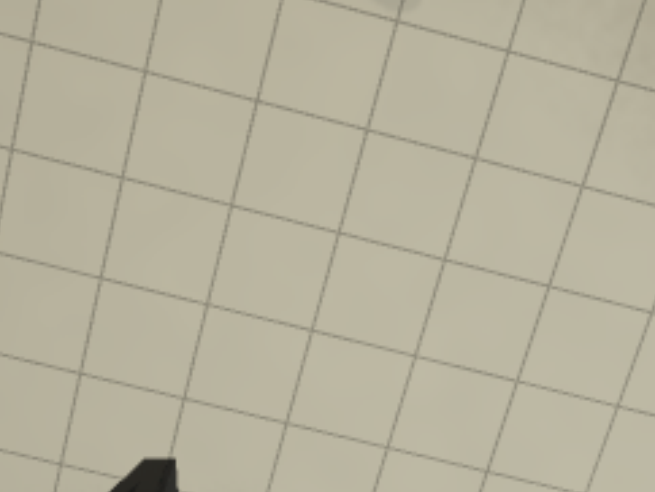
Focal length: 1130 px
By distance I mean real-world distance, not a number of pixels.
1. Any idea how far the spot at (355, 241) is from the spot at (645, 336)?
98 mm.
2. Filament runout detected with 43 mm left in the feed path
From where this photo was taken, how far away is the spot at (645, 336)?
361 mm.
